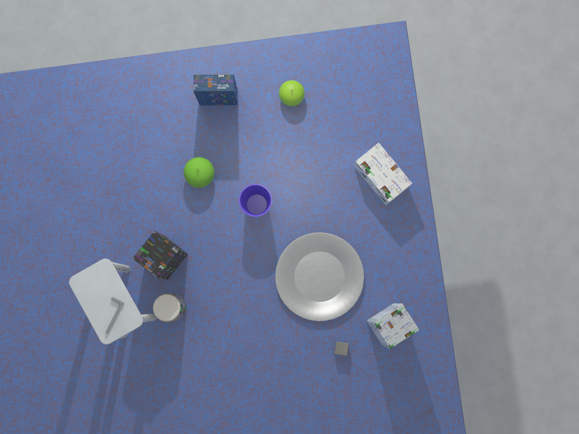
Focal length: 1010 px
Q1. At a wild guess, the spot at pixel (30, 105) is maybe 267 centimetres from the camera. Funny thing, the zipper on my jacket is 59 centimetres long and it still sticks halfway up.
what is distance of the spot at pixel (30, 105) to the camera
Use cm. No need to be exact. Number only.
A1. 245

